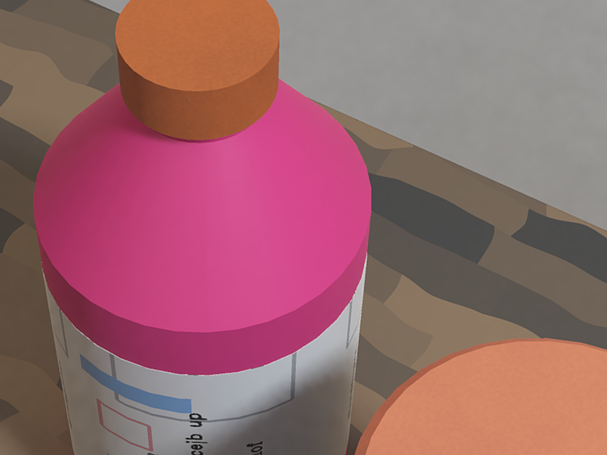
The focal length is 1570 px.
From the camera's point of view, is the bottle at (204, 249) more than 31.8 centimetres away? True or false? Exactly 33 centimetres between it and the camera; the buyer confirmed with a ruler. true
